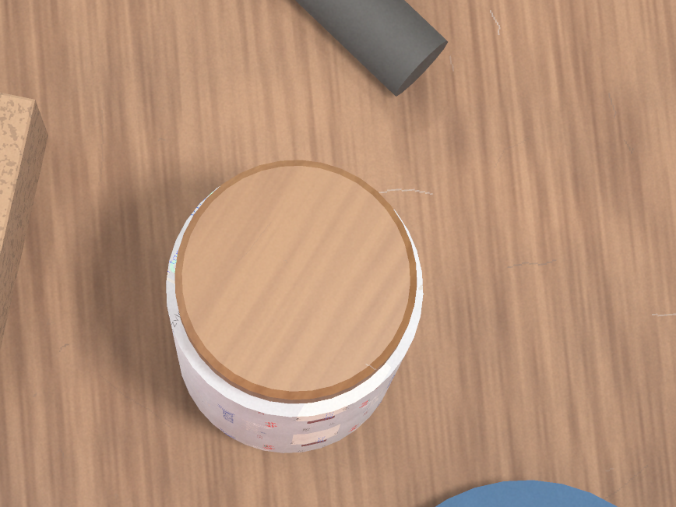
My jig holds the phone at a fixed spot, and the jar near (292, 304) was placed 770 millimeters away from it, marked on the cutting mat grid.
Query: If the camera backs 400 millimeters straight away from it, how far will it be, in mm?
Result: 1170 millimeters
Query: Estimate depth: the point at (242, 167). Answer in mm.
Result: approx. 940 millimeters
